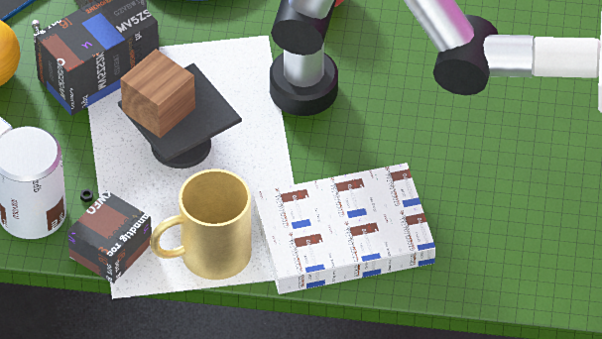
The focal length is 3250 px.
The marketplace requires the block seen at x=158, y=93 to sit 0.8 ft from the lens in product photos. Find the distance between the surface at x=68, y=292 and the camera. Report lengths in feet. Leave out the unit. 14.4
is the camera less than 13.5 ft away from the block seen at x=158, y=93 yes
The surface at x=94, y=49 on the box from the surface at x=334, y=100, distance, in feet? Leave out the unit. 0.9
